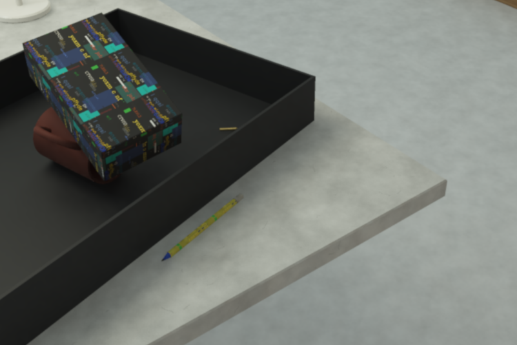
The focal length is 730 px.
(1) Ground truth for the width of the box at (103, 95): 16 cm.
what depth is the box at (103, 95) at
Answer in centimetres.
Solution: 118.6 cm
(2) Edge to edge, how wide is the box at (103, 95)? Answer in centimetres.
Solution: 16 cm
